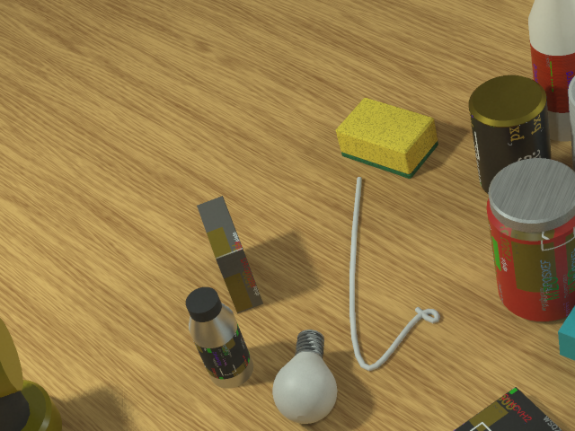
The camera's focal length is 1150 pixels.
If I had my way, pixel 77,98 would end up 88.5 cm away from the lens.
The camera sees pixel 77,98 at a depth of 144.4 cm.
